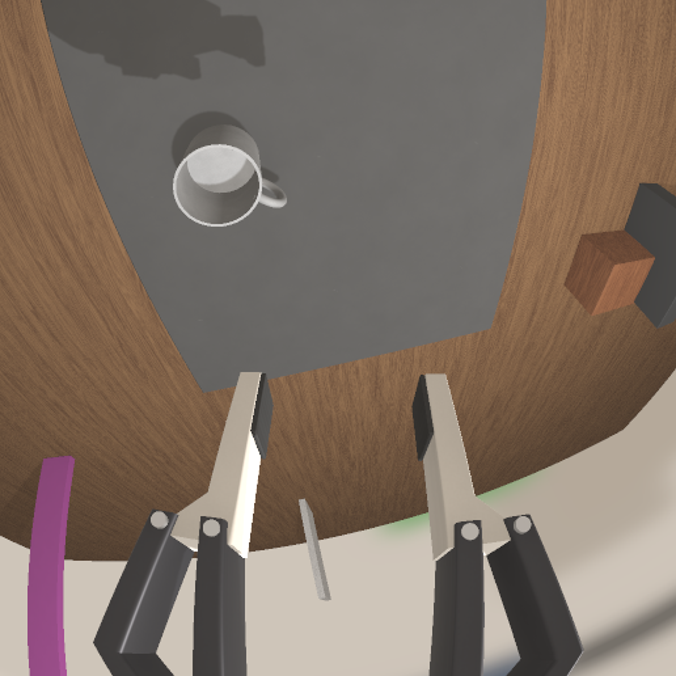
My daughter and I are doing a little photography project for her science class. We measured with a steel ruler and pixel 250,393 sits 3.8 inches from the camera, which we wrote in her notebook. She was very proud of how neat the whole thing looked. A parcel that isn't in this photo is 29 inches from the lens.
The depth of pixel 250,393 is 3.8 inches.
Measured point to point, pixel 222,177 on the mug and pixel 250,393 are 12.2 inches apart.
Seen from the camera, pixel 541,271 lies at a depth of 51 inches.
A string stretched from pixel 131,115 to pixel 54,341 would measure 43.6 inches.
